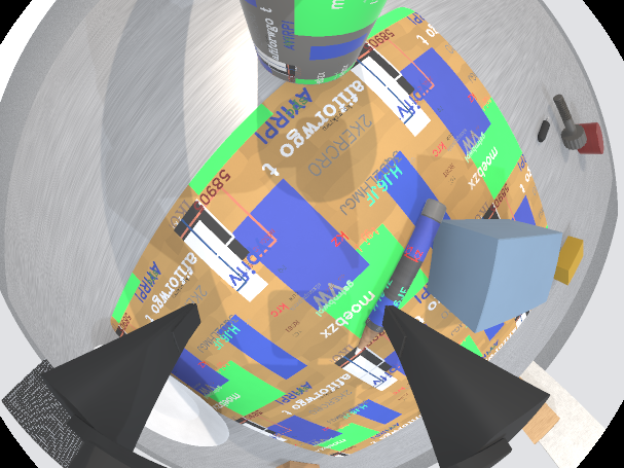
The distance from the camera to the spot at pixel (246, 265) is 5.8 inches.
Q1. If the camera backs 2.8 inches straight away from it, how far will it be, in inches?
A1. 8.6 inches

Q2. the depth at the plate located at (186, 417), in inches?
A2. 7.1 inches

